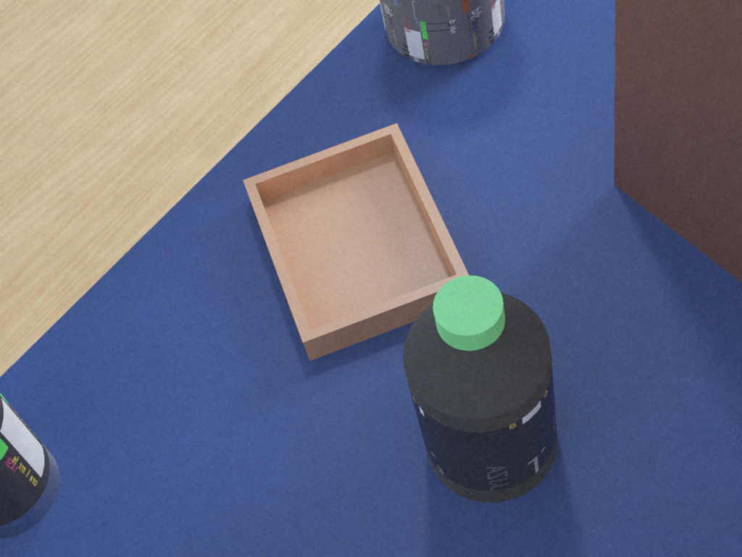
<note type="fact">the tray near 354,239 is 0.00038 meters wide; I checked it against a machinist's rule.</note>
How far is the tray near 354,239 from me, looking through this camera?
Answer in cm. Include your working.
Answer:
0.00038 meters can't be right, so I'll go by the picture.
Physical size ~ 9.6 cm
Edges: (276, 270), (437, 210)
Apparent size = sqrt((437 - 276)**2 + (270 - 210)**2) = 172 px
Focal length ~ 1300 px
Depth = focal length * physical size / apparent size = 1300 * 9.6 / 172 = 72.6 cm
